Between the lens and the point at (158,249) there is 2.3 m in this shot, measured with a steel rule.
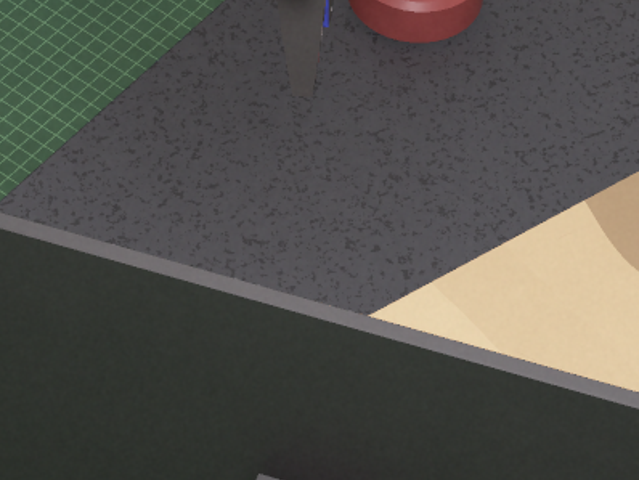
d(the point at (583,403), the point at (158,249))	0.7 m
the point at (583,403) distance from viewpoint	1.6 m
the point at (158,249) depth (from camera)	2.3 m
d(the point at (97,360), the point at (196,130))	0.7 m
